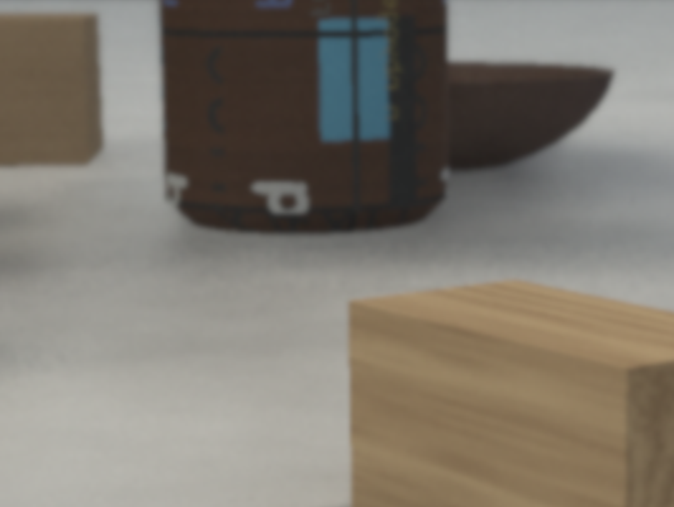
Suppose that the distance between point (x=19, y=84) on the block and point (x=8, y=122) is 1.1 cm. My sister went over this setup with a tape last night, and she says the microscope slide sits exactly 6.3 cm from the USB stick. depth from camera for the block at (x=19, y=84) 55.6 cm
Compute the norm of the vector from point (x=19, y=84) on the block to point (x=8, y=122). 1.1 cm
